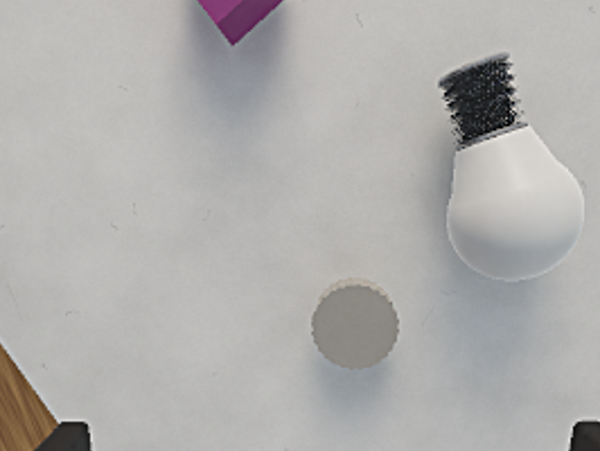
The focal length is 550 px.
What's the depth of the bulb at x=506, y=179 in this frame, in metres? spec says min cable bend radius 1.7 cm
0.192 metres.

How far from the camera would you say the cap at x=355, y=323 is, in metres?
0.217 metres.

